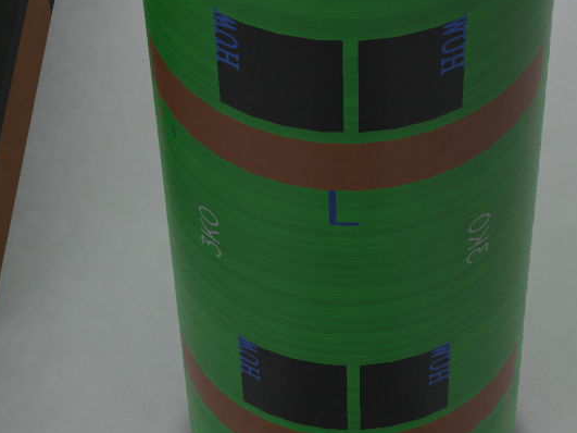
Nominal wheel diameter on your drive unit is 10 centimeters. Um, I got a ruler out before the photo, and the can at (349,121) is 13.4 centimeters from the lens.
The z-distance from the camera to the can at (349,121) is 13.4 centimeters.
